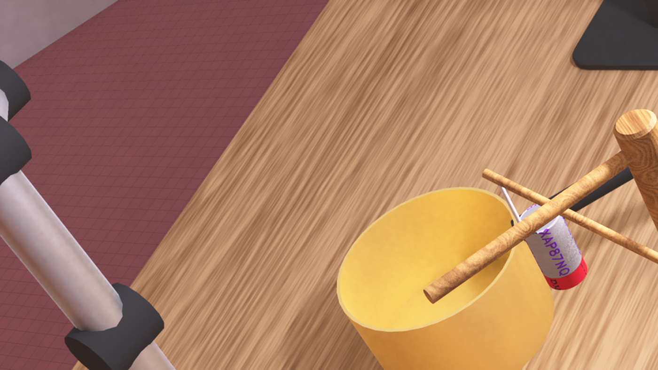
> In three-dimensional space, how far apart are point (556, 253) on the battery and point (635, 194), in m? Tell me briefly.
The distance is about 0.535 m.
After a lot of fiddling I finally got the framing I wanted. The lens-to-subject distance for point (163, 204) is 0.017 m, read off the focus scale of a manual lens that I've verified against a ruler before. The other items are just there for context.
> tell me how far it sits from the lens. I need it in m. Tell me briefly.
I think there's been a mix-up: it looks like 3.451 m, not 0.017 m.
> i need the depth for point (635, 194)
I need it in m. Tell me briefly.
1.441 m.
